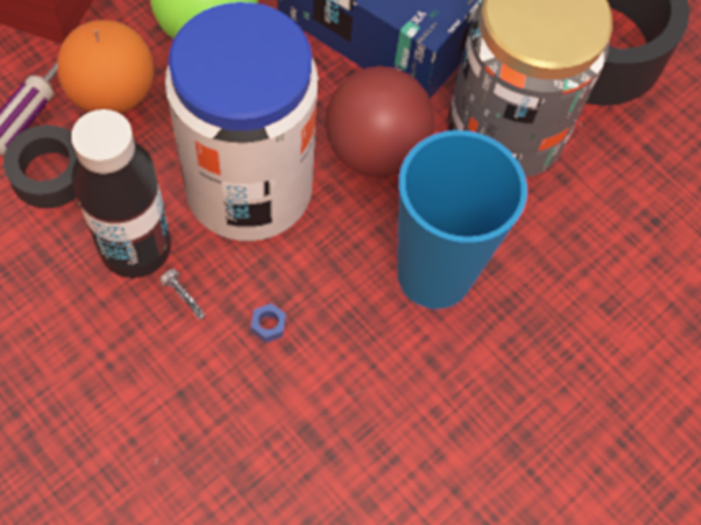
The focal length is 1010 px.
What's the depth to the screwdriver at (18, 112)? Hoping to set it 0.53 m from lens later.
about 0.64 m
